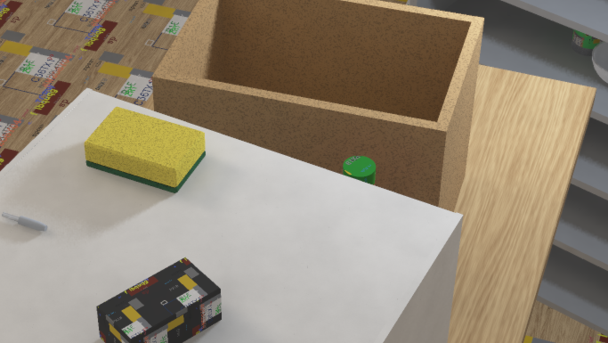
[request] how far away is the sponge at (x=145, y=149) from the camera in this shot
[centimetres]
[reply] 121.6 cm
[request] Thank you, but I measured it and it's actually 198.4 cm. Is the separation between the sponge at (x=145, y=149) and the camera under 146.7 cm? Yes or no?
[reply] no
